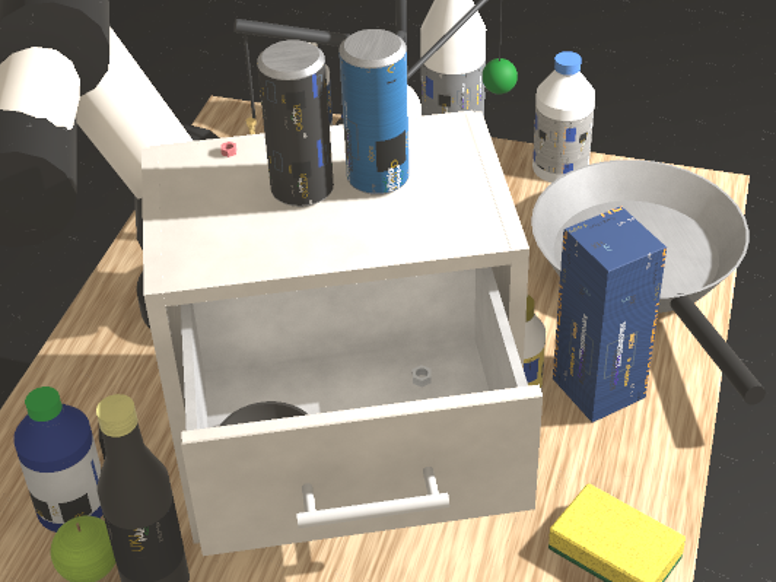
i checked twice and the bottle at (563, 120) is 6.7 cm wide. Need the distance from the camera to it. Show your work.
Physical span = 6.7 cm (given)
Edge pixels: (536, 115), (593, 118)
Span in pixels = √((593 - 536)² + (118 - 115)²) = 57 px
Focal length ≈ 1350 px
Depth = focal length × physical span / span in pixels = 1350 × 6.7 / 57 = 158.7 cm
